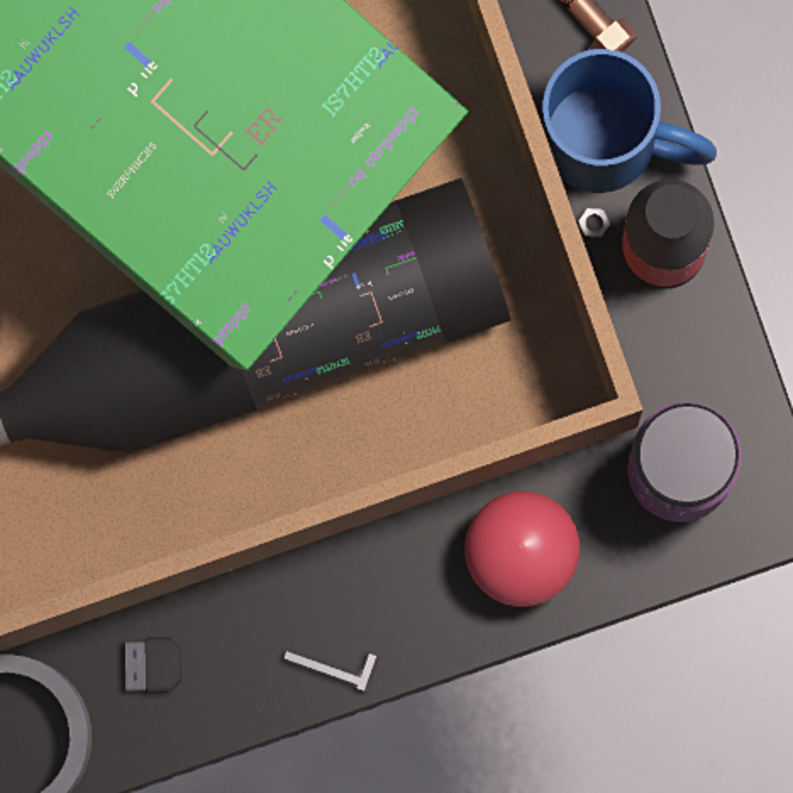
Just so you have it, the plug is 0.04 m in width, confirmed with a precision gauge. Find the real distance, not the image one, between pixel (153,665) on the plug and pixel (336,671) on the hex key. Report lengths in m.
about 0.13 m
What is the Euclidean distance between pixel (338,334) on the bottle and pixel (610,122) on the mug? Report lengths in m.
about 0.28 m
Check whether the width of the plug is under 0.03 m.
no
